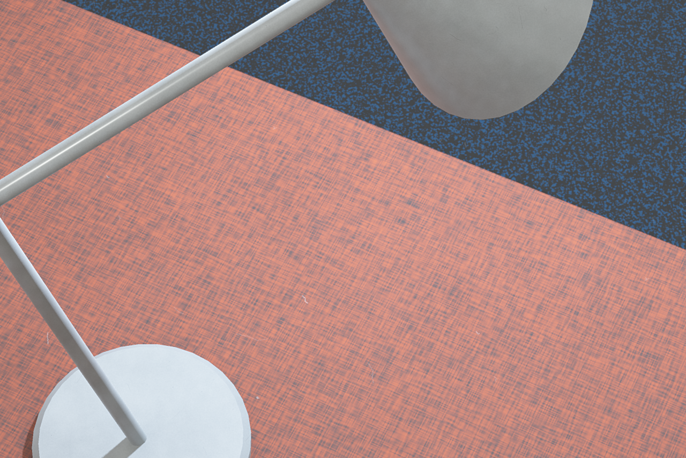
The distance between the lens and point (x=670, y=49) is 2.41 m.
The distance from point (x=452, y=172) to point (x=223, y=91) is 0.19 m.
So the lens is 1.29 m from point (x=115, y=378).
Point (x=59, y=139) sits 1.42 m from the camera.
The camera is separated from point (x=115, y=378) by 1.29 m.
